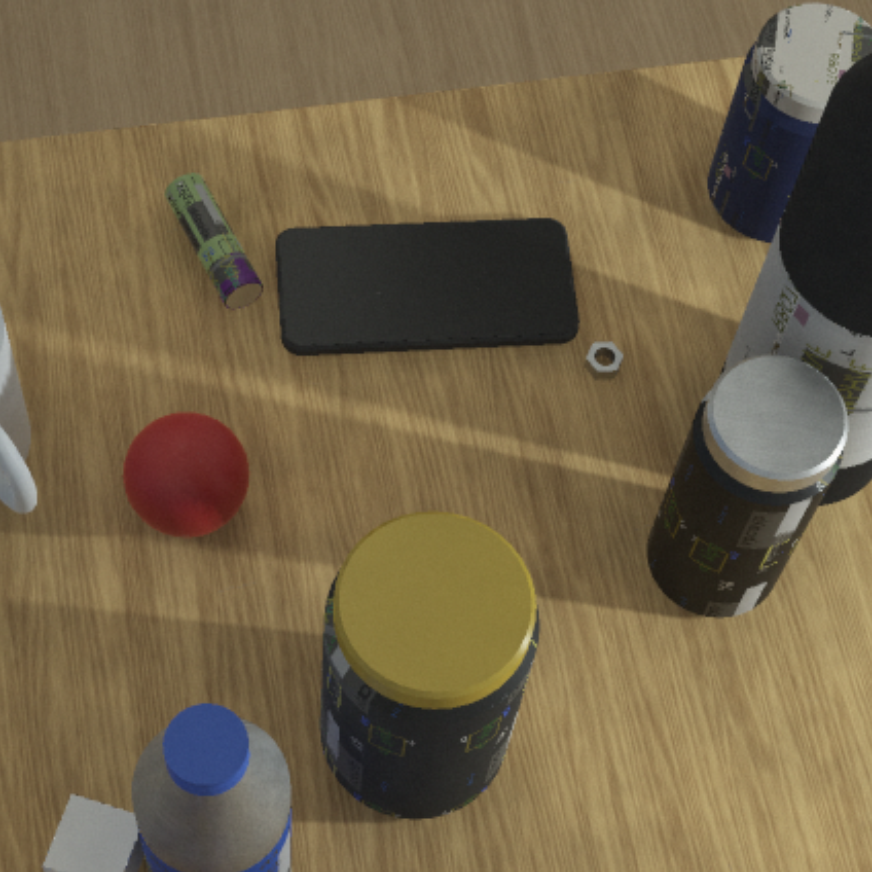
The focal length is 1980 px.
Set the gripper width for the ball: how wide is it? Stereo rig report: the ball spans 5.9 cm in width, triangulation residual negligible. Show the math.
Real size = 5.9 cm (as stated)
There's nothing to calculate: the width is 5.9 cm.
